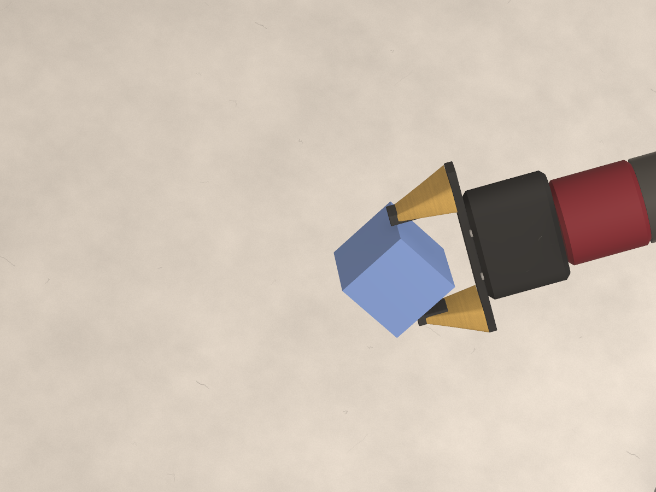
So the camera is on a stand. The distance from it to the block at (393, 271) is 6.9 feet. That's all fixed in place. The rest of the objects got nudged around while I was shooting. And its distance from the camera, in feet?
6.9
